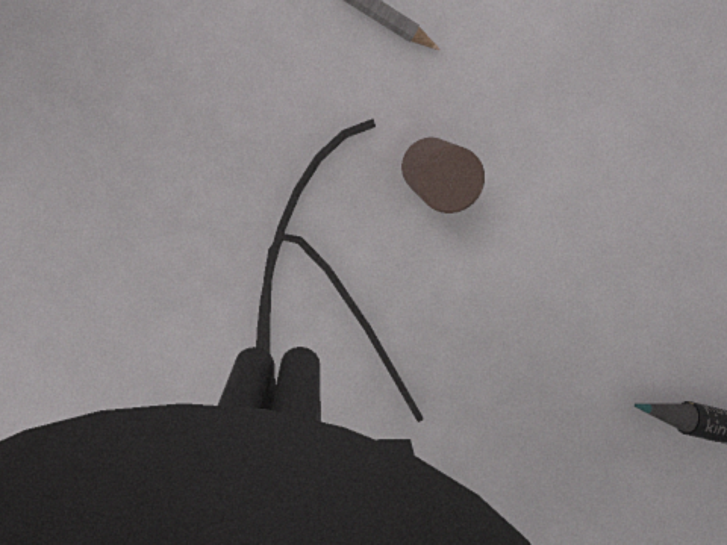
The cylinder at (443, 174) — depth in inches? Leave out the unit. 8.3
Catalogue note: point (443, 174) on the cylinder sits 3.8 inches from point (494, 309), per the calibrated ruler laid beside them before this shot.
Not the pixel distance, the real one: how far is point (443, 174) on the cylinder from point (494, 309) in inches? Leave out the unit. 3.8
